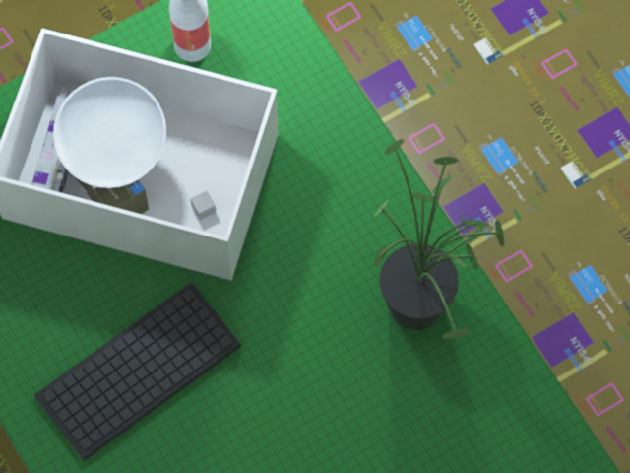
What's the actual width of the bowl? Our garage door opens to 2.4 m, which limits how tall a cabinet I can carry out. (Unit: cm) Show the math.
Distance from the camera ≈ 343.2 cm
Edge pixels: (70, 171), (149, 93)
Size in pixels = √((149 − 70)² + (171 − 93)²) = 111 px
Focal length ≈ 2210 px
Real size = distance from the camera × size in pixels ÷ focal length = 343.2 × 111 ÷ 2210 = 17.2 cm
